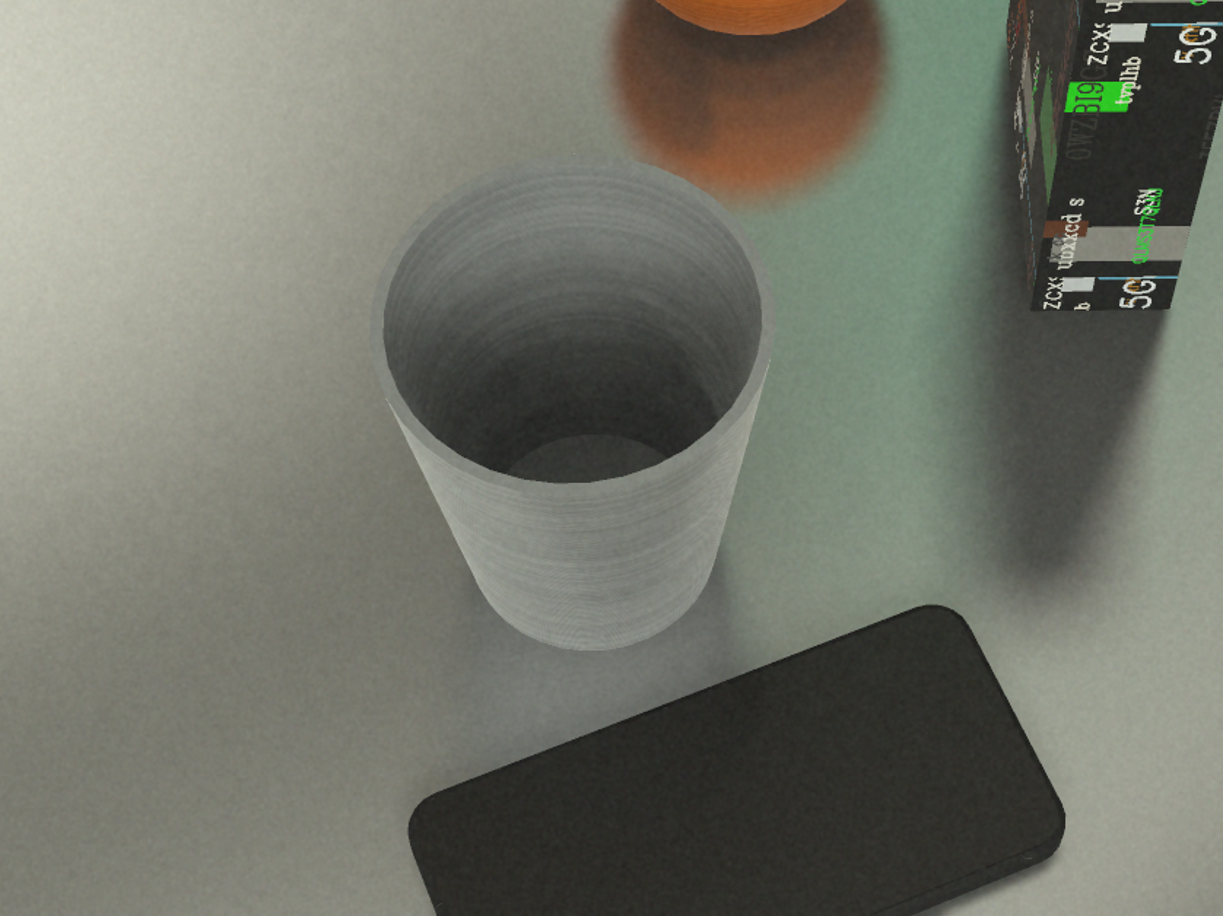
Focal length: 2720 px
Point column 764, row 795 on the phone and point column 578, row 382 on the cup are 11.5cm apart.
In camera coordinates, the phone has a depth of 64.3cm.
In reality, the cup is 8.6cm wide.
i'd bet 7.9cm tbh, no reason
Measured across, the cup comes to 8.6cm.
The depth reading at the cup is 68.2cm.
